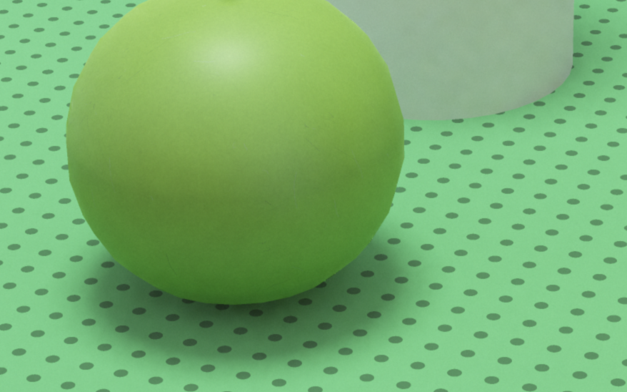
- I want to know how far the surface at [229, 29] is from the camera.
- 506 millimetres.
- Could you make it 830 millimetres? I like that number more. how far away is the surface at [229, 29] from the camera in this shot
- 506 millimetres.
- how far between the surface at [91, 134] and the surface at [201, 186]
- 30 millimetres.
